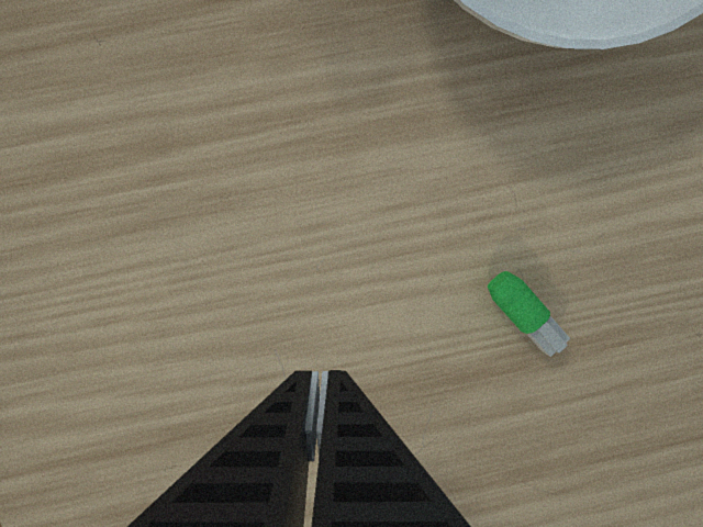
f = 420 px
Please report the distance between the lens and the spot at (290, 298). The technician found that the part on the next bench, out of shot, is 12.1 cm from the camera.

18.2 cm.

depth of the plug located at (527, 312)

17.6 cm.

